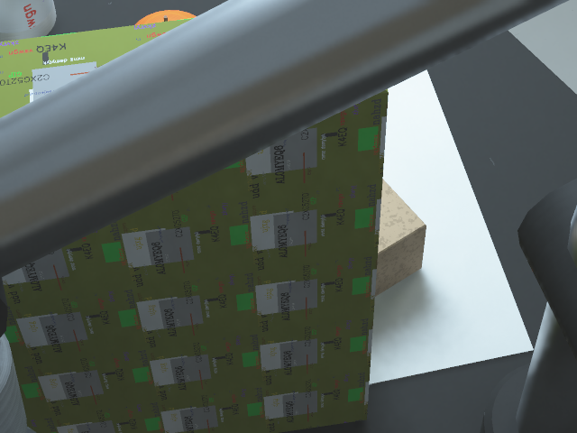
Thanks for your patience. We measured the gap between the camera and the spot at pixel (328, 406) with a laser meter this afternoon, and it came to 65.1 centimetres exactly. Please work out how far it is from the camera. 65.1 centimetres.
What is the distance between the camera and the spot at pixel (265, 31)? 34.9 centimetres.
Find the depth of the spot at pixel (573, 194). 51.4 centimetres.
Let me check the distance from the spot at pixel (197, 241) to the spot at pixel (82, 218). 14.7 centimetres.
